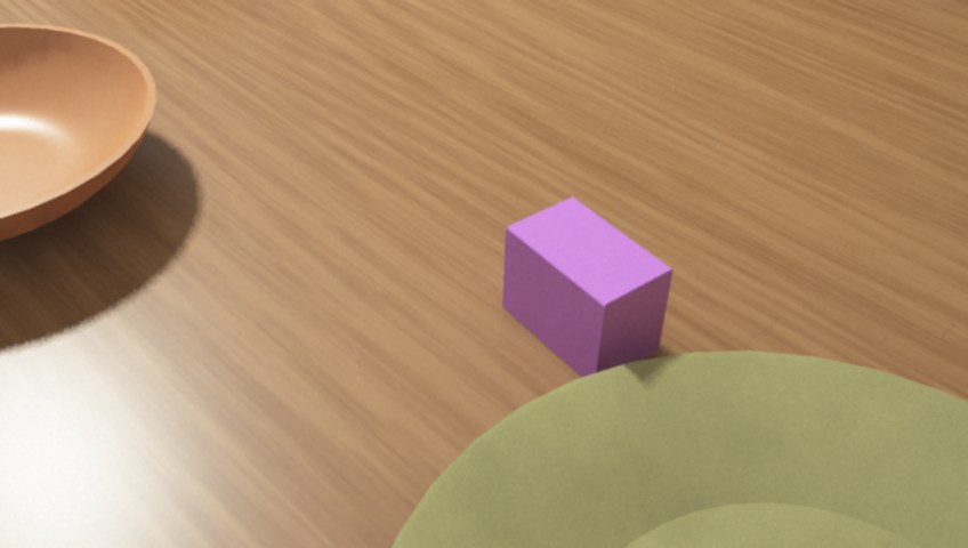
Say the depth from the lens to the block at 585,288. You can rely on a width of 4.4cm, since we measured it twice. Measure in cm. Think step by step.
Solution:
True size ≈ 4.4 cm (as stated)
Edges: (543, 342), (621, 234)
Apparent size = √((621 − 543)² + (342 − 234)²) = 133 px
Focal length ≈ 1040 px
Distance = focal length × true size / apparent size = 1040 × 4.4 / 133 = 34.4 cm
